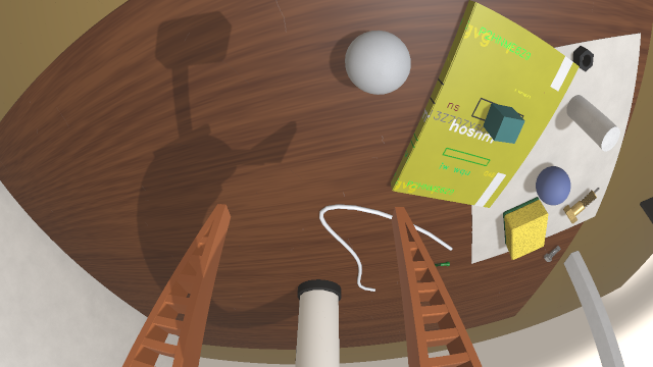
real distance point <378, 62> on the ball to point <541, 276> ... 742 millimetres
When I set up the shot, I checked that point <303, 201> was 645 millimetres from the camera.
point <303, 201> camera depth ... 645 millimetres
